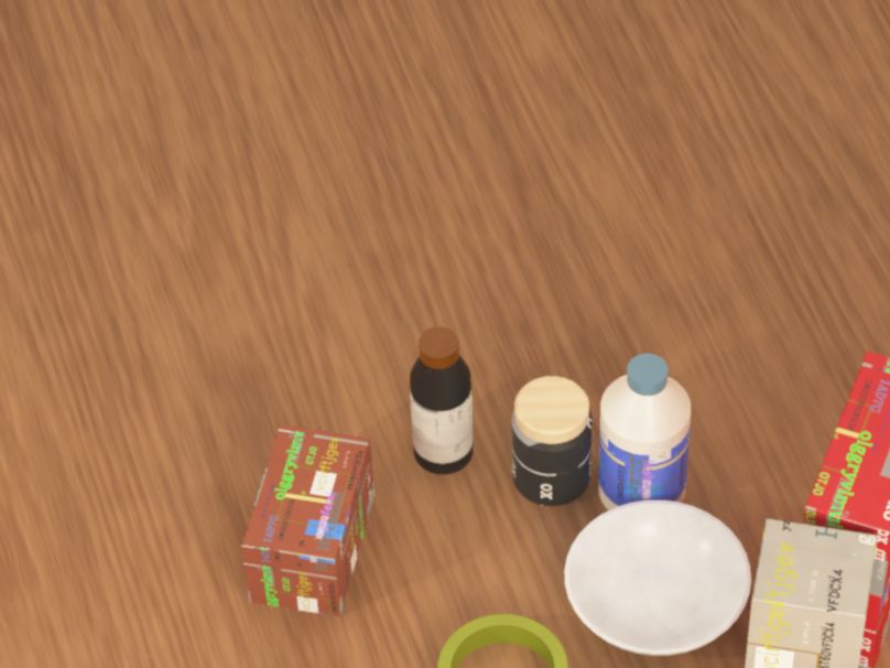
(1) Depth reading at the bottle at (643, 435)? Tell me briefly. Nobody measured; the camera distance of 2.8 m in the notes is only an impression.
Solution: The distance between the lens and the bottle at (643, 435) is 2.21 m.
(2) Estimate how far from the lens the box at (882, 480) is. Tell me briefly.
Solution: The distance between the lens and the box at (882, 480) is 2.09 m.
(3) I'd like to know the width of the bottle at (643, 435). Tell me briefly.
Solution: Edge to edge, the bottle at (643, 435) spans 0.07 m.
